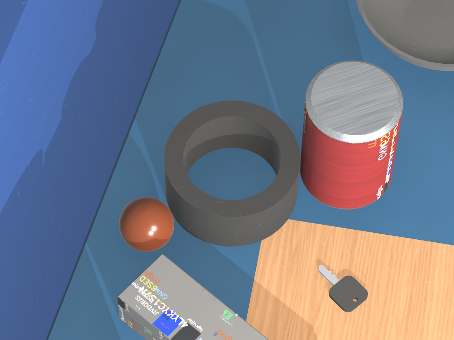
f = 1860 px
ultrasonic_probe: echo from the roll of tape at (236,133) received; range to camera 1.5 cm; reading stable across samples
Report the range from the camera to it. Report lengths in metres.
About 1.49 meters, going by the photo. Is 1.5 cm a typo?
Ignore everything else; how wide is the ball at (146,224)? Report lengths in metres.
about 0.04 meters
